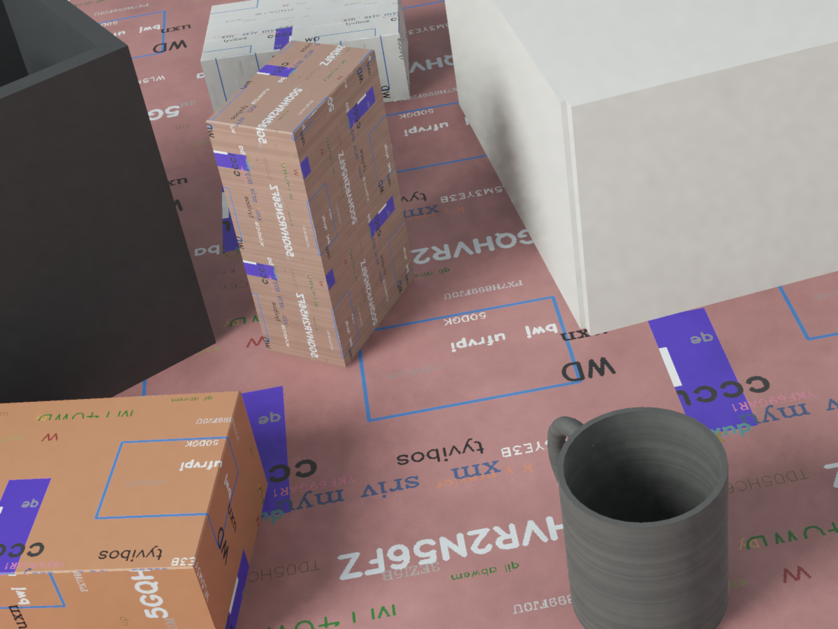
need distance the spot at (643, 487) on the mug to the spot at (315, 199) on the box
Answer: Around 253mm.
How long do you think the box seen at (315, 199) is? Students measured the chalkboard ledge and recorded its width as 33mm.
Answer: It's 200mm long.
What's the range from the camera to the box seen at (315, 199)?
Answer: About 823mm.
